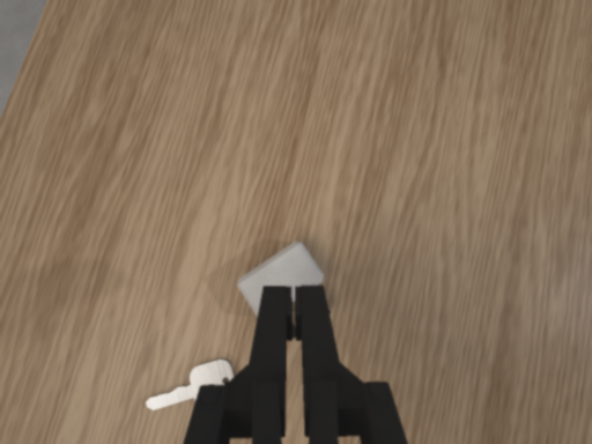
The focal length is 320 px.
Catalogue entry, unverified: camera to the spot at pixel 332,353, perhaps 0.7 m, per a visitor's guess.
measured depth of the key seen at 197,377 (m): 0.186
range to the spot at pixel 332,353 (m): 0.1
